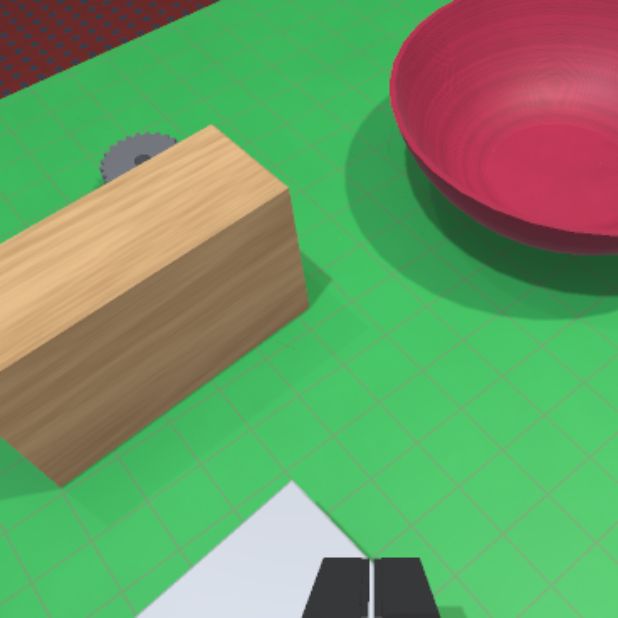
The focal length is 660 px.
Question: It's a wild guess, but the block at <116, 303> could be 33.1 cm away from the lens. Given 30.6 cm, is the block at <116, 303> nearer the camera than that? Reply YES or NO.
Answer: YES

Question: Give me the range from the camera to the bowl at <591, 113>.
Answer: about 38.8 cm

